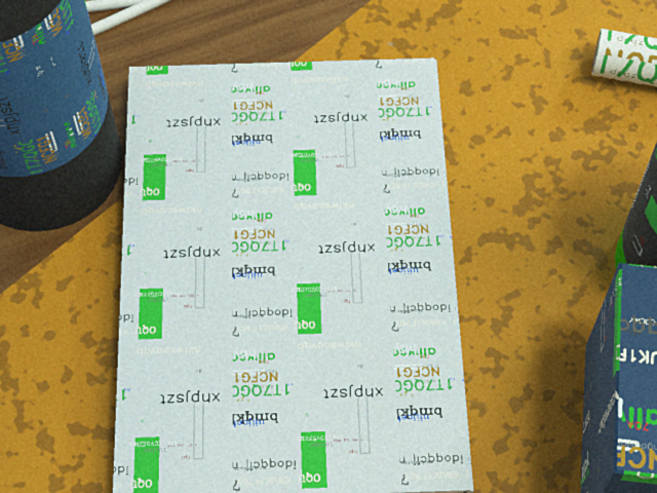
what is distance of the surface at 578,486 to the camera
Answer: 47.3cm
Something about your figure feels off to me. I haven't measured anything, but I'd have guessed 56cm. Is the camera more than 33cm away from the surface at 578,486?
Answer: yes
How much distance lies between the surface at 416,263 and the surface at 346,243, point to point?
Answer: 2.6cm
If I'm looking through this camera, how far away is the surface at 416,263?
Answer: 49.9cm
